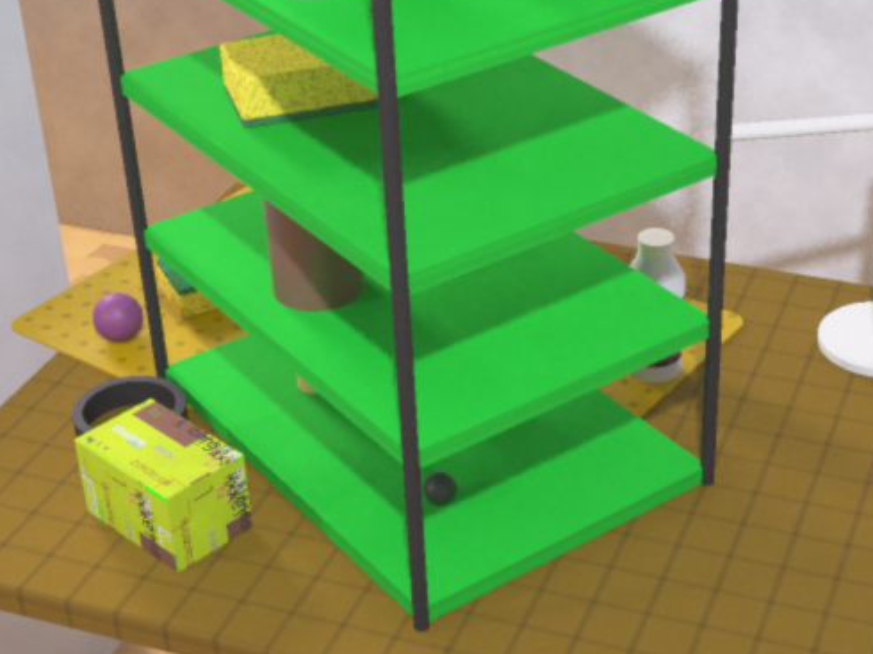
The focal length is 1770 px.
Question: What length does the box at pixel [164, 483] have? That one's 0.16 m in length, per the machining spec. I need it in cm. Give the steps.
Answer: Actual size ≈ 16.0 cm (your figure)
Answer: 16.0 cm
